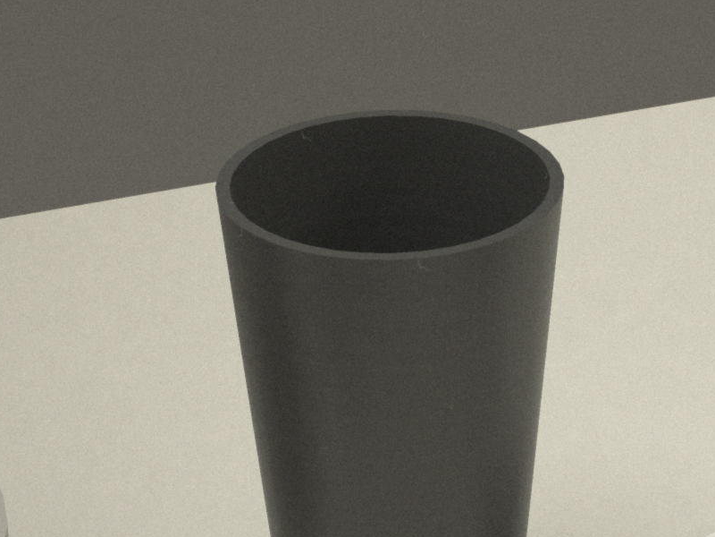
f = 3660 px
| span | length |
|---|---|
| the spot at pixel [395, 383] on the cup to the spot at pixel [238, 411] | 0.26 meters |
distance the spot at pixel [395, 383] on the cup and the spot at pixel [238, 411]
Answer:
0.26 meters, as you mentioned.
